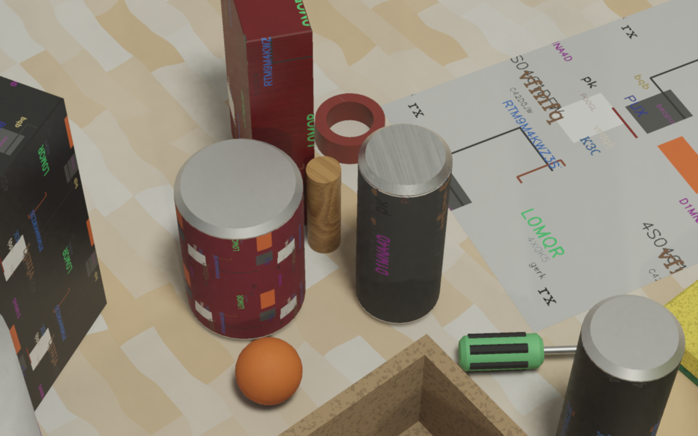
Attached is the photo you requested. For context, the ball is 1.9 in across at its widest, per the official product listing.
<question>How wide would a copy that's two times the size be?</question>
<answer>3.8 in</answer>
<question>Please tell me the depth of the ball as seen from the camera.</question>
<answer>41.5 in</answer>
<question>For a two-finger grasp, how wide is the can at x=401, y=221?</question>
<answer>2.5 in</answer>
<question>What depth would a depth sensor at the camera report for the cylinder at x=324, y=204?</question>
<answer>44.3 in</answer>
